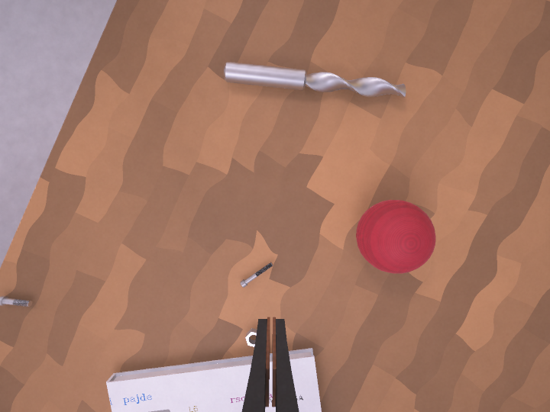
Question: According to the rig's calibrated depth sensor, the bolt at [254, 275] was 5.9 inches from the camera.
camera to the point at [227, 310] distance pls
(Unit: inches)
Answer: ~6.1 inches

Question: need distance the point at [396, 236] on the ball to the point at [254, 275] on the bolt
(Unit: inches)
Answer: ~2.9 inches

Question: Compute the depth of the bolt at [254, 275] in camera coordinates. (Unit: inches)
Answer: 5.9 inches

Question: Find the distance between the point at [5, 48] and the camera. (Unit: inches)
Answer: ~32.4 inches

